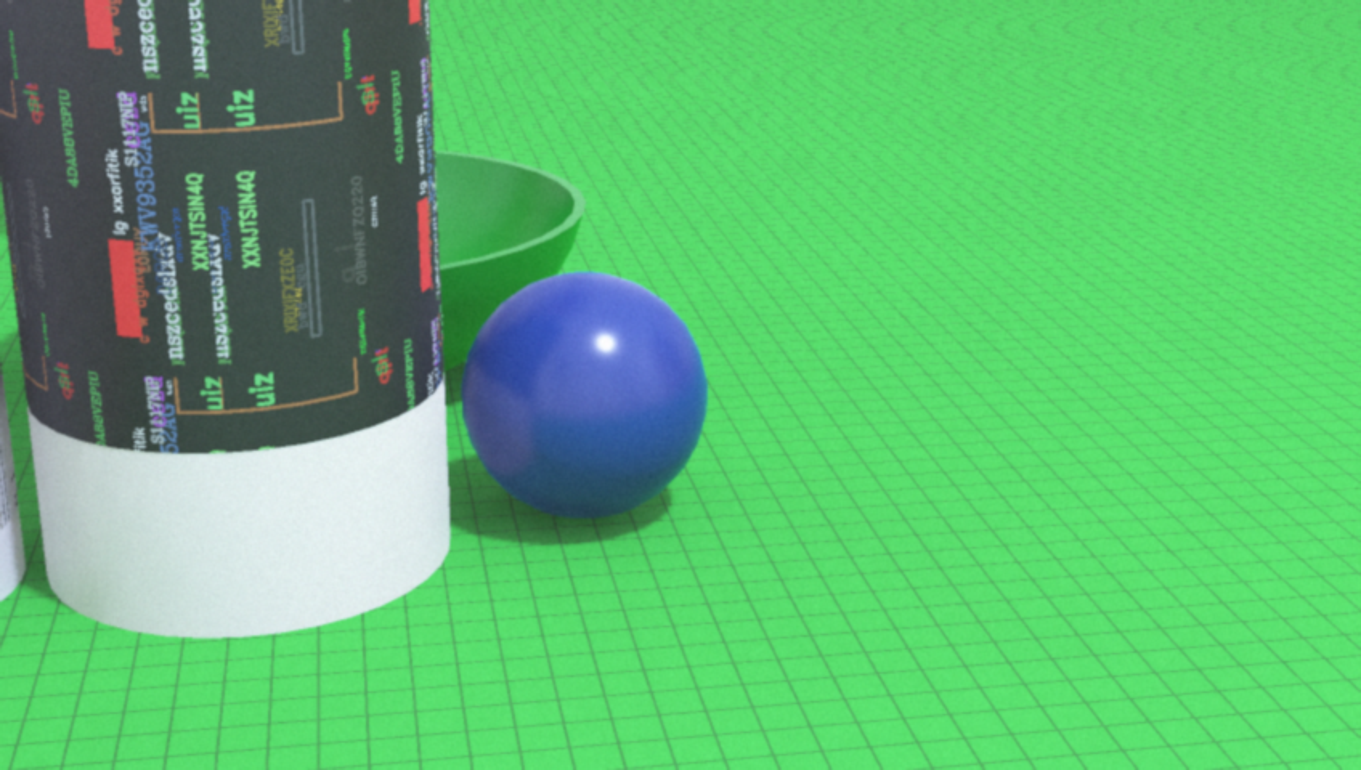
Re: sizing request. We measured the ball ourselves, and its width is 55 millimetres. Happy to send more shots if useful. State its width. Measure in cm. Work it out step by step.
Actual span ≈ 5.5 cm (from the question)
No estimate is needed, so the answer is 5.5 cm.
